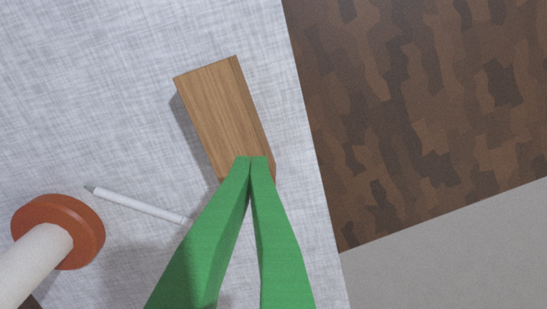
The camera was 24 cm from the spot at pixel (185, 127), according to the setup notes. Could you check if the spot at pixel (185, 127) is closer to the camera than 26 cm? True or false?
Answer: True
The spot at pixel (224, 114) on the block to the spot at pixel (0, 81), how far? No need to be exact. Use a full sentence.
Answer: The segment joining the spot at pixel (224, 114) on the block and the spot at pixel (0, 81) has a length of 19 cm.
